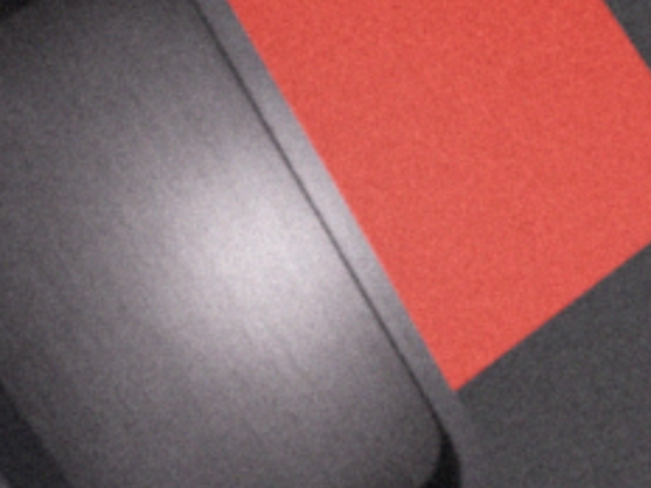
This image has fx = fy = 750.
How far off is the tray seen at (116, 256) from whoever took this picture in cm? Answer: Its depth is about 25.5 centimeters.
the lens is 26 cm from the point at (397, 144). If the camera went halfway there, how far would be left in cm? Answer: It works out to 13 centimeters.
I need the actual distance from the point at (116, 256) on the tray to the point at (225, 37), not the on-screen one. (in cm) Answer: It comes to 8.3 centimeters.
